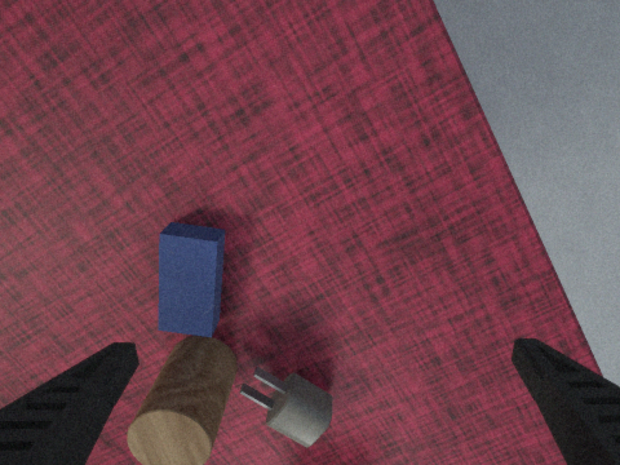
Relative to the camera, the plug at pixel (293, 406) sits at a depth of 0.225 m.
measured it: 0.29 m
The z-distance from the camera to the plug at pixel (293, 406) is 0.29 m.
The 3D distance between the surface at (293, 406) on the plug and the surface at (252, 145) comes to 0.16 m.
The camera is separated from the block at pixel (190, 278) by 0.273 m.
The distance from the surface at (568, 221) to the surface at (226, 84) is 1.151 m.
